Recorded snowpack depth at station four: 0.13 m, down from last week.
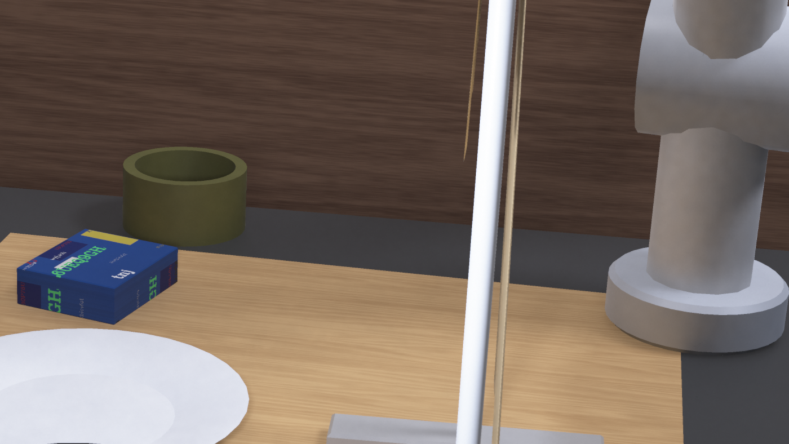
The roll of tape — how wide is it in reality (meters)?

0.09

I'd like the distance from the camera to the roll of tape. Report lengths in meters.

1.36

